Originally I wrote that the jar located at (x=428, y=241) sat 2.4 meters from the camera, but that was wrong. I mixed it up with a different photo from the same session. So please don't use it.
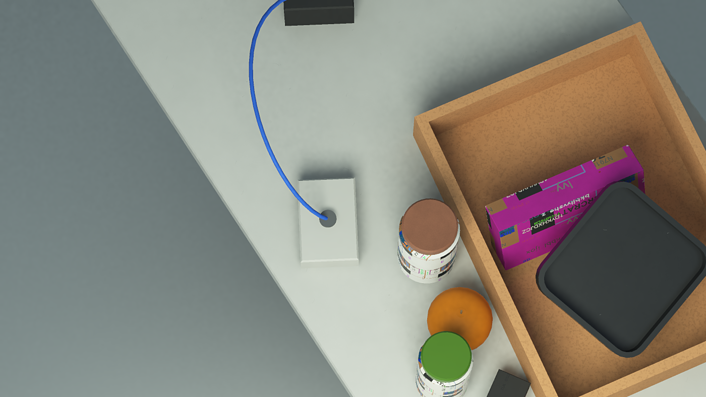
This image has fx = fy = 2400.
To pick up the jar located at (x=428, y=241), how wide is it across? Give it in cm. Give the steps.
Depth ≈ 277.1 cm
Opposite edges: (398, 238), (458, 243)
Size in the image = √((458 - 398)² + (243 - 238)²) = 60 px
Physical size = depth · size in the image / focal length = 277.1 · 60 / 2400 = 6.9 cm
